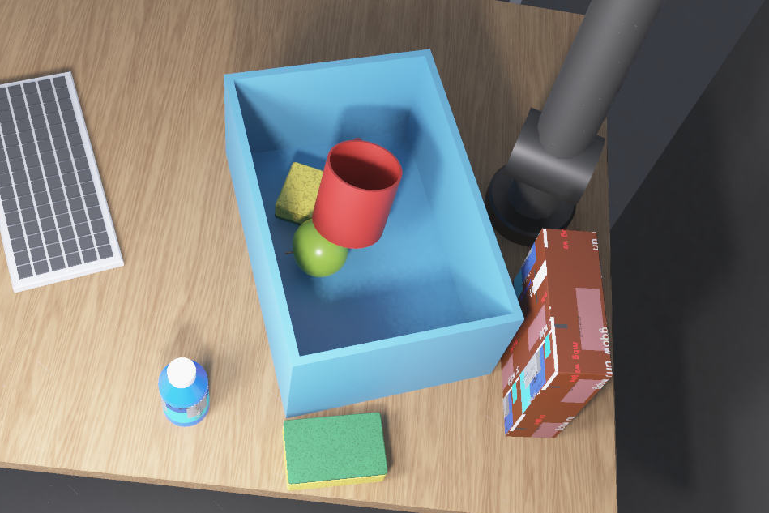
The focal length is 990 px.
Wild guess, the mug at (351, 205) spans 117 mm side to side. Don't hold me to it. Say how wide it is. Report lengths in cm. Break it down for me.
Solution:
Depth: about 116.4 cm
Opposite edges: (321, 182), (391, 206)
Size in pixels = sqrt((391 - 321)^2 + (206 - 182)^2) = 74 px
Real size = depth * size in pixels / focal length = 116.4 * 74 / 990 = 8.7 cm
